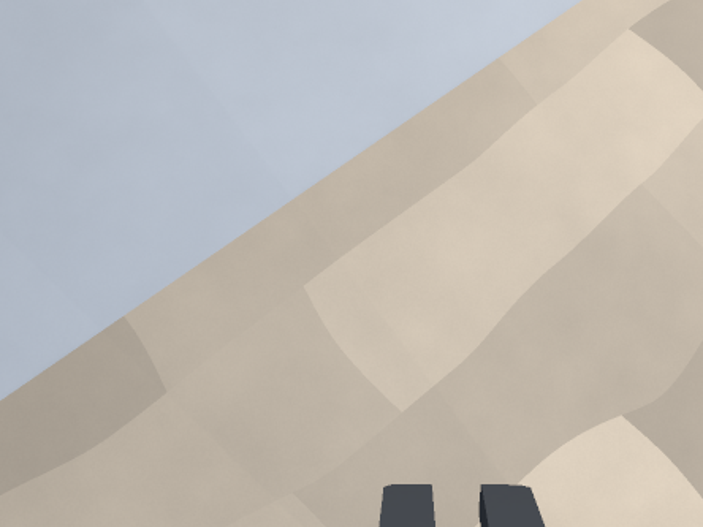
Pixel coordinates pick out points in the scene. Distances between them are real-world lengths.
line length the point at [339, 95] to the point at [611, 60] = 11.5 cm.
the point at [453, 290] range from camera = 27.4 cm.
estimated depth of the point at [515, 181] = 29.1 cm.
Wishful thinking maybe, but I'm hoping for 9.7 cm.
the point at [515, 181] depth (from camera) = 29.1 cm.
